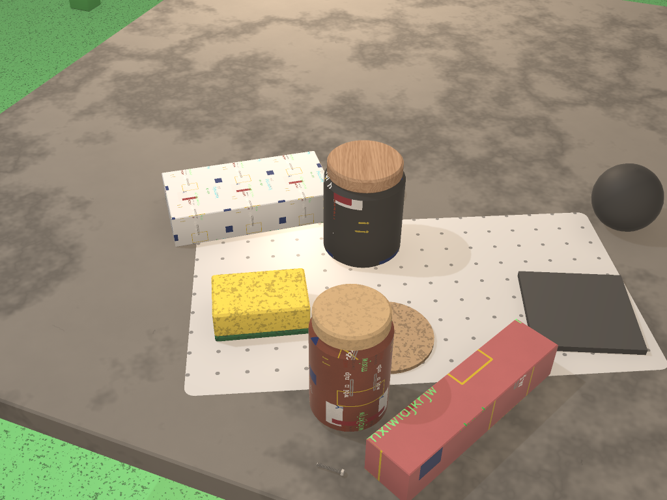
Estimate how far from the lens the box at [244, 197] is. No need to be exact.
about 81 cm
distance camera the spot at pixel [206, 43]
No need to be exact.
about 118 cm
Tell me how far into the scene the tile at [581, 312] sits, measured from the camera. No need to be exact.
about 73 cm
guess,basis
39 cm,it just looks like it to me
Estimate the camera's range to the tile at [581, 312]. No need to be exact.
about 73 cm
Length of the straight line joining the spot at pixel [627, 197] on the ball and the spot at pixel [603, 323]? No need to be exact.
about 15 cm
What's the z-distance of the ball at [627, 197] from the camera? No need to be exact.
about 79 cm
